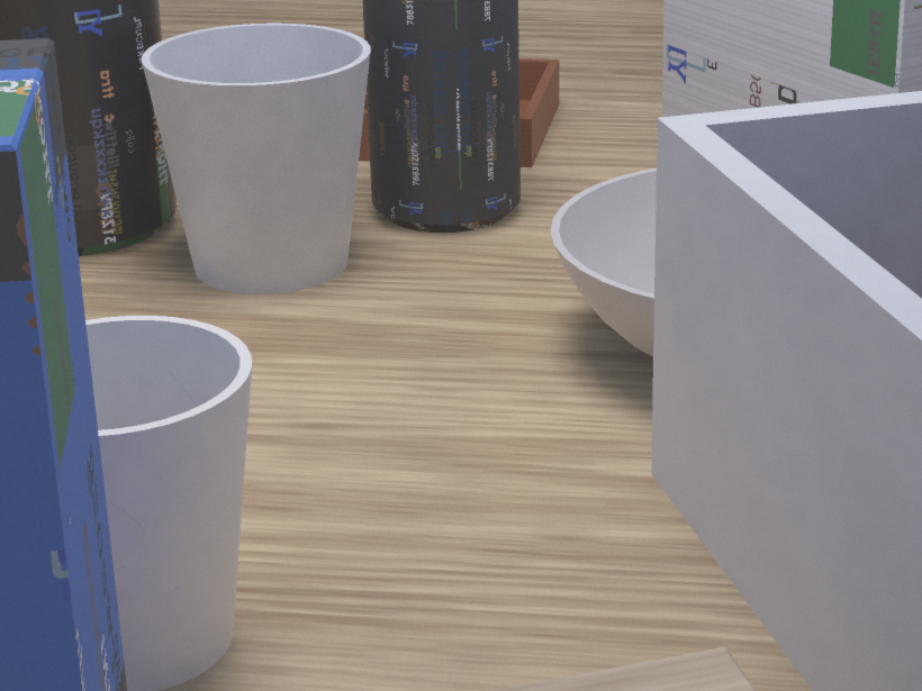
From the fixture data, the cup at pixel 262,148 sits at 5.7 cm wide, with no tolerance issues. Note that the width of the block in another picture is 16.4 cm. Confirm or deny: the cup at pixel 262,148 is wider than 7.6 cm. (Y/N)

N.

